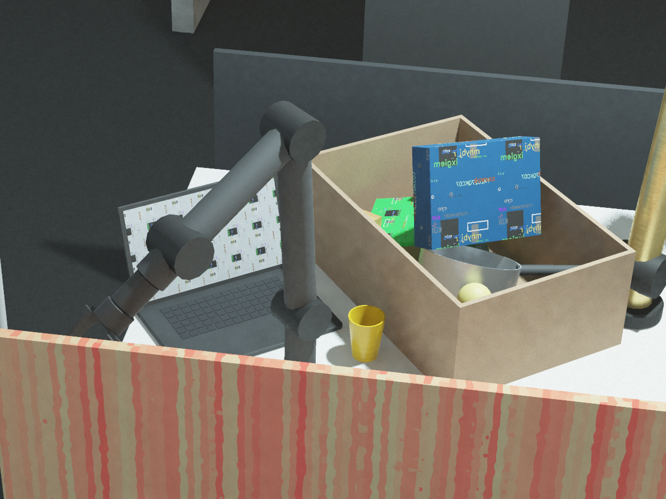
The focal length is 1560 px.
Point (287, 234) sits 8.8 feet from the camera.
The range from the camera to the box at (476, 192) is 10 feet.
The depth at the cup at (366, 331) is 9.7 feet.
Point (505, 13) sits 13.7 feet from the camera.
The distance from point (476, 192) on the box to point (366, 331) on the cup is 1.2 feet.
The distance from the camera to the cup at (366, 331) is 9.7 feet.
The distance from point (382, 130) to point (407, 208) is 1.8 feet.
